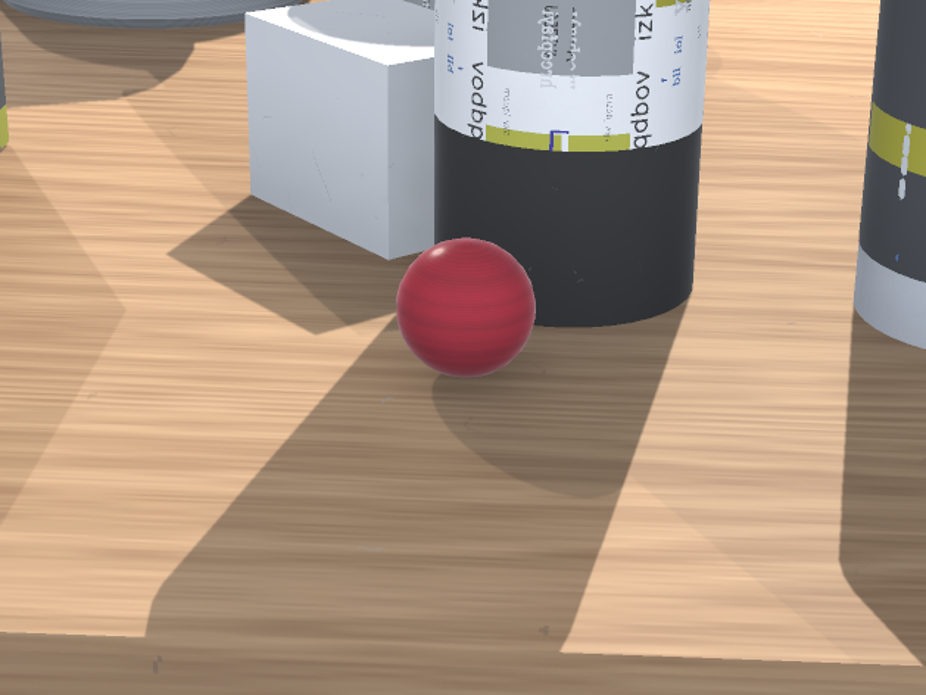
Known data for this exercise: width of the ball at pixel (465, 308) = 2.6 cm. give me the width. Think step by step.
Physical span = 2.6 cm (given)
So the width is 2.6 cm.
